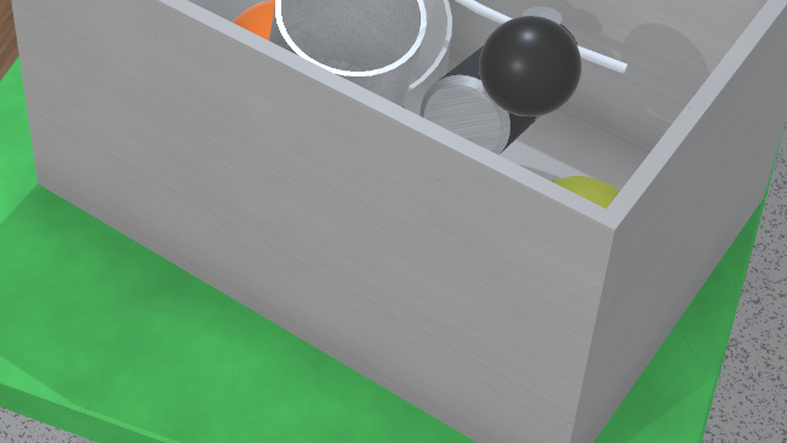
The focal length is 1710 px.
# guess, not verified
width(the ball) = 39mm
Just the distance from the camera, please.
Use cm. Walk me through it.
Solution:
True span ≈ 5.3 cm
Edge pixels: (479, 66), (581, 66)
Apparent span = 581 − 479 = 102 px
Depth = focal length × true span / apparent span = 1710 × 5.3 / 102 = 88.9 cm
